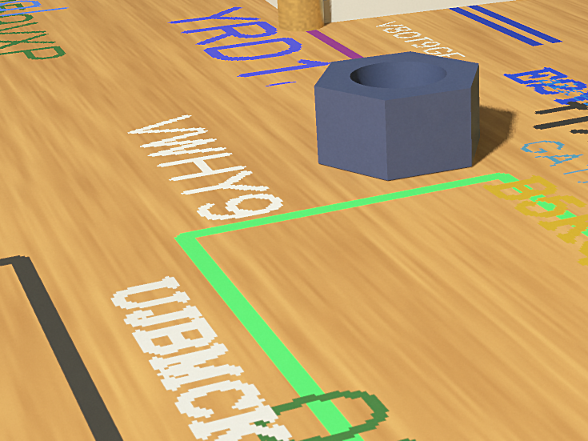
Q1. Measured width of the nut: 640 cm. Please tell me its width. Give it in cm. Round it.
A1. That 640 cm doesn't fit this picture. I'd estimate 3 cm.

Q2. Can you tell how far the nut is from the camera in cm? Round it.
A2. Its depth is about 27 cm.

